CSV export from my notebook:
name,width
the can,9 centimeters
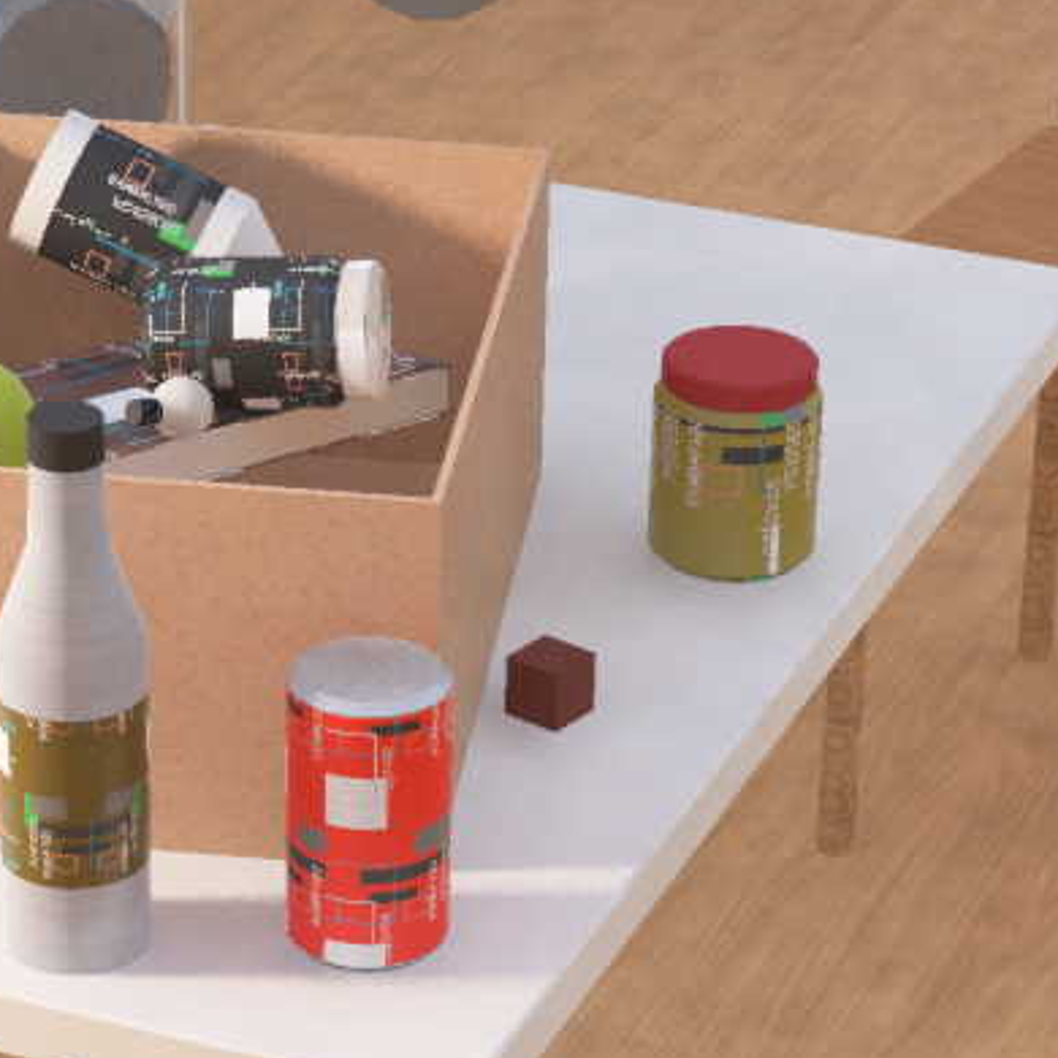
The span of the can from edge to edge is 9 centimeters.
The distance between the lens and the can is 252 centimeters.
